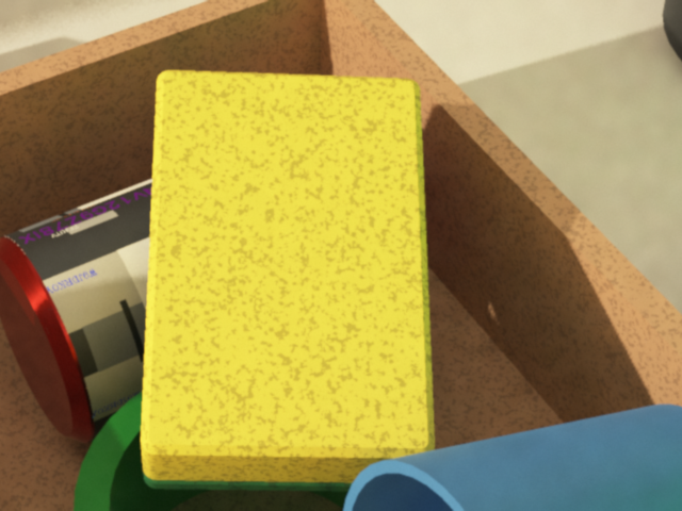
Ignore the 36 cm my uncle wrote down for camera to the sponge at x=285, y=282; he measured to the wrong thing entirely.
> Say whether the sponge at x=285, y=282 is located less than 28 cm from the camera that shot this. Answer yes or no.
no
